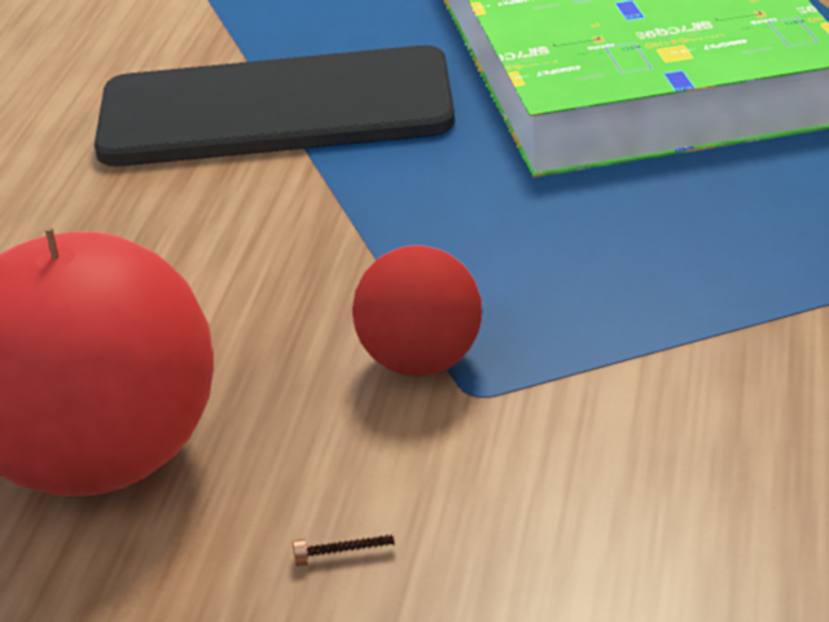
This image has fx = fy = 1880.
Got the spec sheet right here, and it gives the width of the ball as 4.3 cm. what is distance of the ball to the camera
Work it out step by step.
True span = 4.3 cm (as stated)
Endpoints: (352, 310), (481, 310)
Apparent span = 481 - 352 = 129 px
Depth = focal length × true span / apparent span = 1880 × 4.3 / 129 = 62.7 cm
